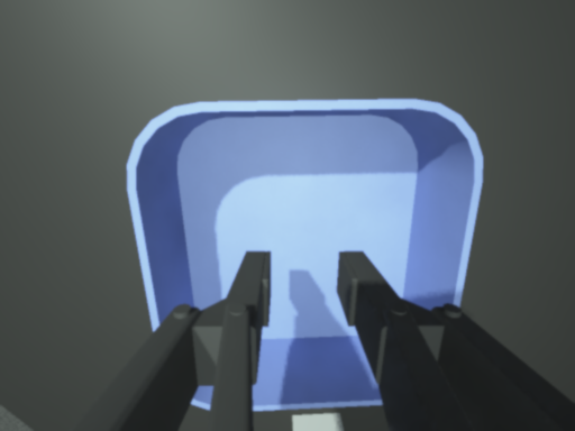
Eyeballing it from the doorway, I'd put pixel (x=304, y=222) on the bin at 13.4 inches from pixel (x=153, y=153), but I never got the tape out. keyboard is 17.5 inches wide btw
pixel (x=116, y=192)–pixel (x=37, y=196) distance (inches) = 1.7
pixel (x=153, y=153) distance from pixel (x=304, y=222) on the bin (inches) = 3.5
